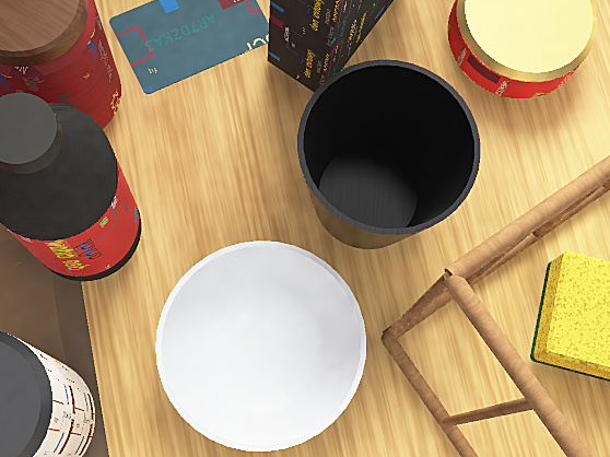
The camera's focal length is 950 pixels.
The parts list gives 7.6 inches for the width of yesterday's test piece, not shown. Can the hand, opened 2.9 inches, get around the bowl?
nope

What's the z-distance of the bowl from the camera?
about 20.4 inches

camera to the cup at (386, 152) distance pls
about 21.9 inches

